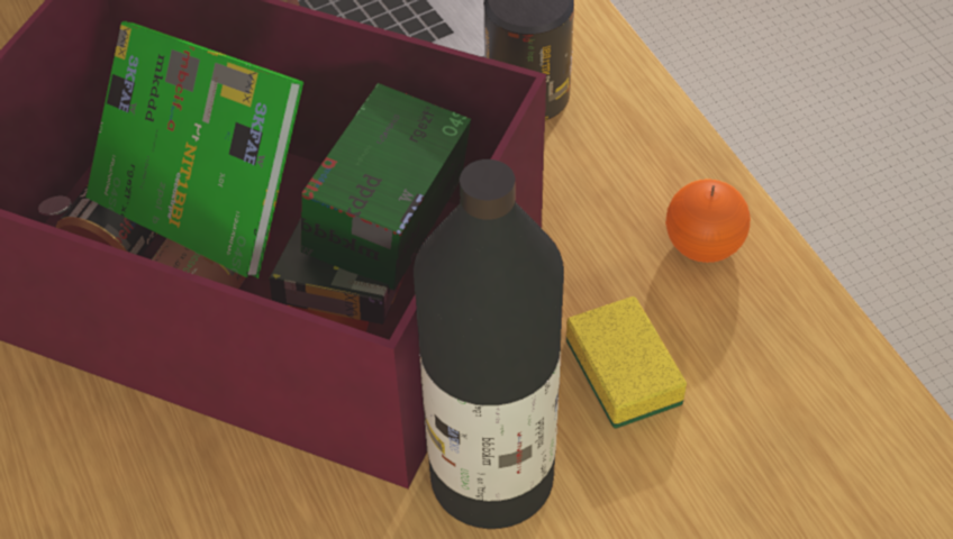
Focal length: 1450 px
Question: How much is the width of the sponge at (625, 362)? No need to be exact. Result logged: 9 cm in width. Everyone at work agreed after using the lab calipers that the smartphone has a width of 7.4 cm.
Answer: 9 cm.

